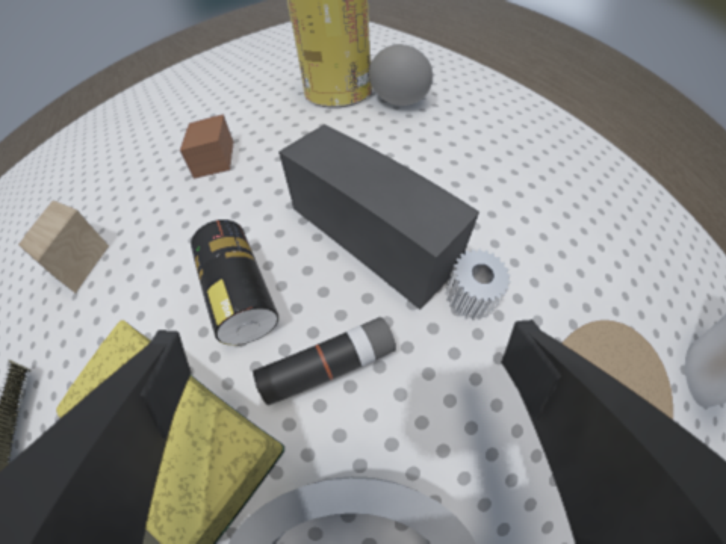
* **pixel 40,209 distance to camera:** 9.3 in
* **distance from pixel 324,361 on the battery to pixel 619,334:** 6.7 in
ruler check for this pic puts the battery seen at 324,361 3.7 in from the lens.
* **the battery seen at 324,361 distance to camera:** 3.7 in
